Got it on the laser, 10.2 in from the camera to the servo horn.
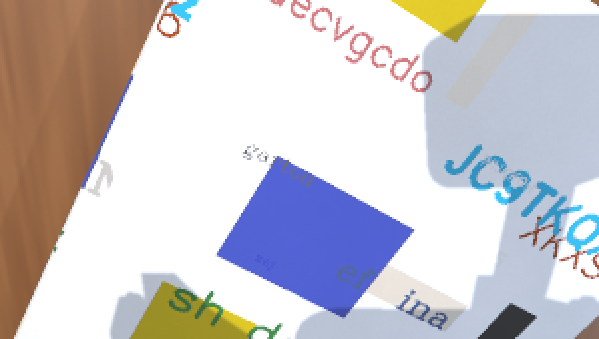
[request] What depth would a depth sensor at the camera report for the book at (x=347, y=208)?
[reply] I'd estimate 6.8 in.
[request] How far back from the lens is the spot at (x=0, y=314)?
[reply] 7.8 in or so.
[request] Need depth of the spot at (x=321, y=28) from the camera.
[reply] I'd estimate 5.9 in.
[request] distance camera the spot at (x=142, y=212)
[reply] Approximately 6.7 in.
